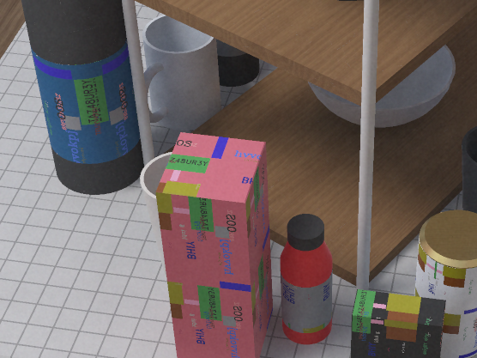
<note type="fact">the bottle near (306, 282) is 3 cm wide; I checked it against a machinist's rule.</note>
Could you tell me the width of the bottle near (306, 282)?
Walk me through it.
Physical size = 3.0 cm (as stated)
So the width is 3.0 cm.
